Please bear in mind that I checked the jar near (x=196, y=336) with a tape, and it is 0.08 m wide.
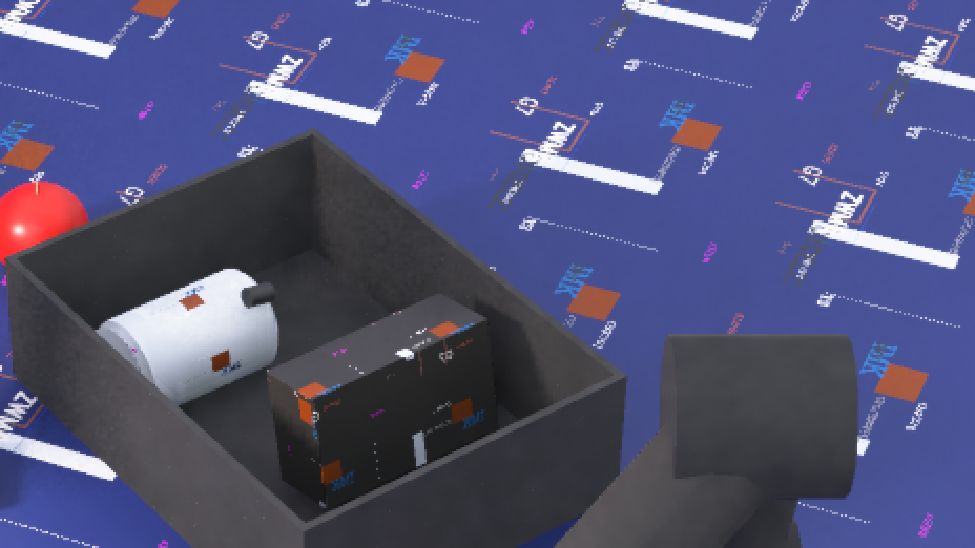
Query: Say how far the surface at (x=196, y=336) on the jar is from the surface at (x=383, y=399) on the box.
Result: I get 0.16 m.
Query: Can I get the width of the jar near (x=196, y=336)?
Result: 0.08 m wide.
